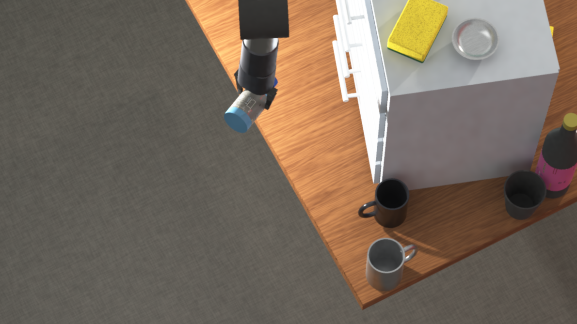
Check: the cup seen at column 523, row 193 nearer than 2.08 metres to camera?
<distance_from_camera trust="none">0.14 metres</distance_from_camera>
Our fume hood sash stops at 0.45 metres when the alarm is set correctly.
no

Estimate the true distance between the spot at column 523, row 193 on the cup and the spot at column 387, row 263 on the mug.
~0.32 metres

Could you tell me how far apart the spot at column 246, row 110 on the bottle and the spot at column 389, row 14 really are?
~0.32 metres

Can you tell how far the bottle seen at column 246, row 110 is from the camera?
~3.23 metres

